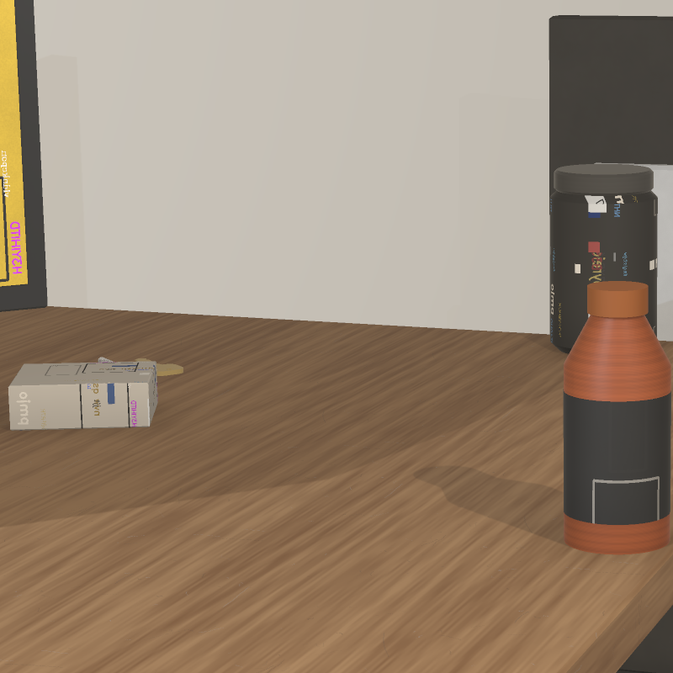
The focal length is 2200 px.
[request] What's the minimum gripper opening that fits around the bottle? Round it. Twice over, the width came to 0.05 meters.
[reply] 0.05 meters
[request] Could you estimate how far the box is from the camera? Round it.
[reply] 1.28 meters
